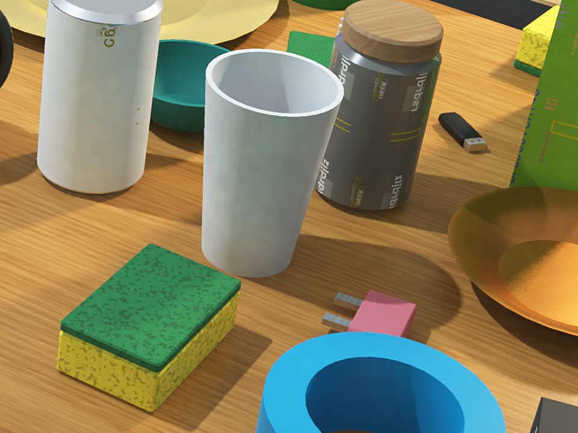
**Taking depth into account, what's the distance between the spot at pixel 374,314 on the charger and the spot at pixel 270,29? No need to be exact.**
It comes to 38 centimetres.

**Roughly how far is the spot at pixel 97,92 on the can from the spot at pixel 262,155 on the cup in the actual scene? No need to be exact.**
The distance is about 12 centimetres.

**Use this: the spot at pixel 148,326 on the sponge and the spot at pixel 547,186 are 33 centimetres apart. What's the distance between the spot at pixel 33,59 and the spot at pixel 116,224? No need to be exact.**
I get 21 centimetres.

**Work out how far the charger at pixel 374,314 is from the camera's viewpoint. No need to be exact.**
The camera is 79 centimetres from the charger at pixel 374,314.

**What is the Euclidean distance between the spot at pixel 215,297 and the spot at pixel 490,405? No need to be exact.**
It comes to 16 centimetres.

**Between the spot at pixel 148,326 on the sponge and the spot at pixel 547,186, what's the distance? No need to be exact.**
I get 33 centimetres.

